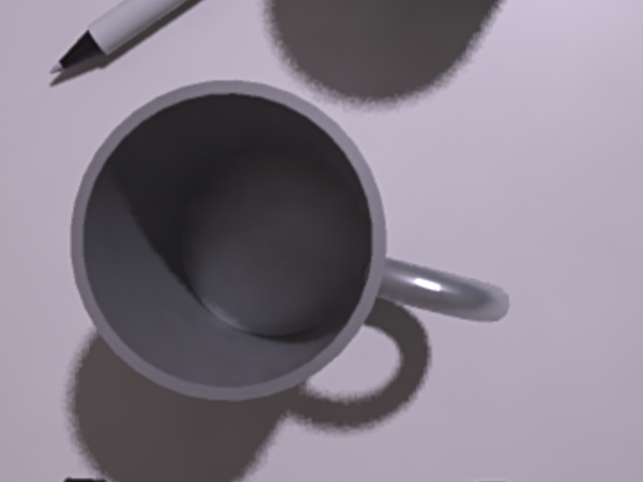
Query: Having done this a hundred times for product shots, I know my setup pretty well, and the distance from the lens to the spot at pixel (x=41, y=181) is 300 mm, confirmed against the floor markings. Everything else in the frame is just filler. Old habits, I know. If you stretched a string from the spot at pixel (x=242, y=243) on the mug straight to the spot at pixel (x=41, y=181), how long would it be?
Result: ~89 mm.
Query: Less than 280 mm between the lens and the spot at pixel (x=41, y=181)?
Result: No.
